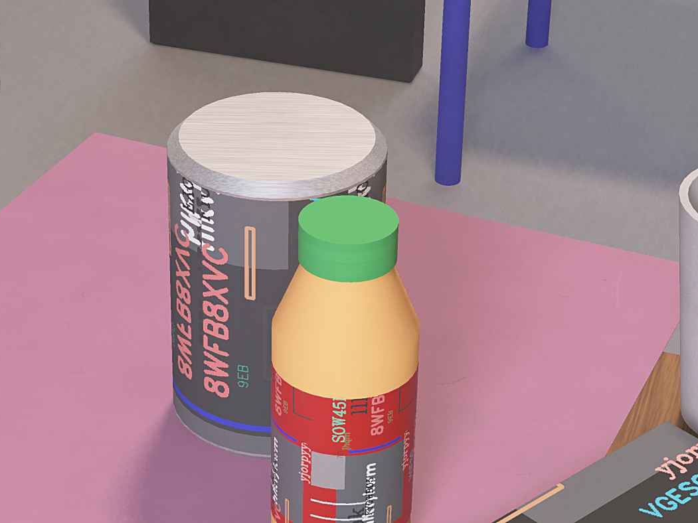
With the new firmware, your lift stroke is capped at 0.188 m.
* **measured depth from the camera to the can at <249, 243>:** 0.657 m
